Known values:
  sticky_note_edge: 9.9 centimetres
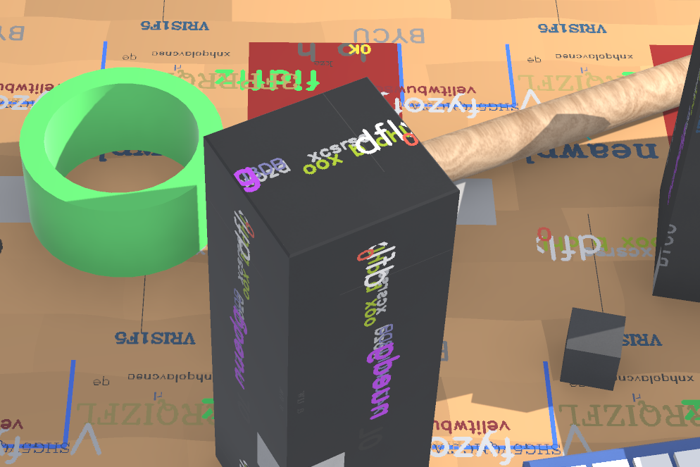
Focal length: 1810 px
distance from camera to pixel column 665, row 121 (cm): 97.6
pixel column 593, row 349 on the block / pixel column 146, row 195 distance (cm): 22.2
